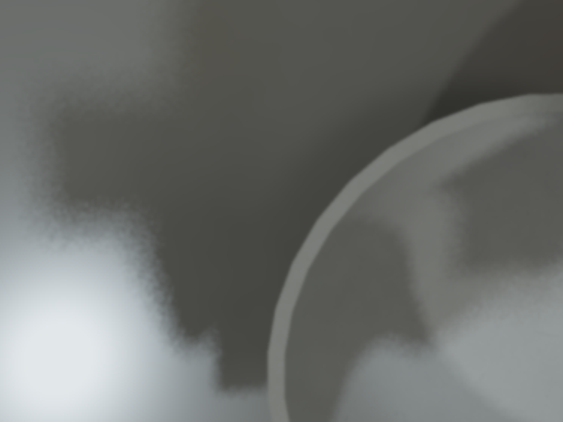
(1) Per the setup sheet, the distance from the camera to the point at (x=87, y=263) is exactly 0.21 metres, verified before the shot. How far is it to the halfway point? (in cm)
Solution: 10.5 cm
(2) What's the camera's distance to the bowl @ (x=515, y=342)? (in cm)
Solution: 22 cm
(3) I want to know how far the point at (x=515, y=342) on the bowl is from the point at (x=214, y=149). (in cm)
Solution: 9.3 cm
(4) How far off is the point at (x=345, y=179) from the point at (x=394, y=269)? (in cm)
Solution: 2.6 cm
